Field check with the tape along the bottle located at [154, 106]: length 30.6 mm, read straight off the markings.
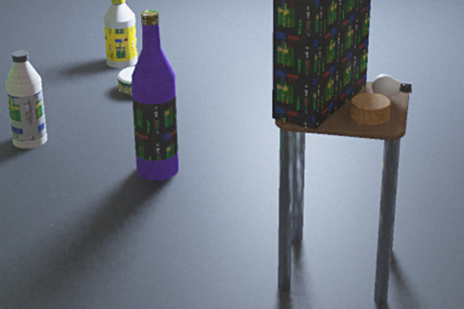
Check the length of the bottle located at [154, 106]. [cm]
About 30.6 cm, going by the photo. Is 30.6 mm a typo?

